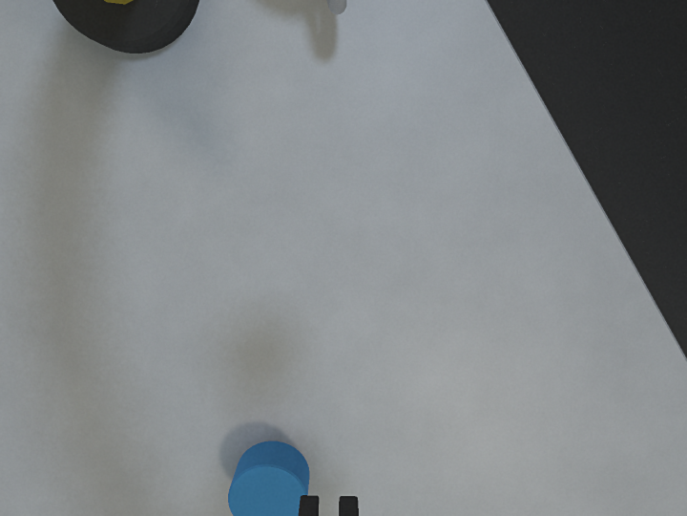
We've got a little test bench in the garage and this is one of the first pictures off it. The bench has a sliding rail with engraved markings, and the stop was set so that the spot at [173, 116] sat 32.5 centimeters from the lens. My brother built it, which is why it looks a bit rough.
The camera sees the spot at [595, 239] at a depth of 34.4 centimeters.
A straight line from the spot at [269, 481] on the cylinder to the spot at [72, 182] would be 24.8 centimeters long.
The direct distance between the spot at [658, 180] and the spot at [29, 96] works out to 70.1 centimeters.
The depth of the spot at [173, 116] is 32.5 centimeters.
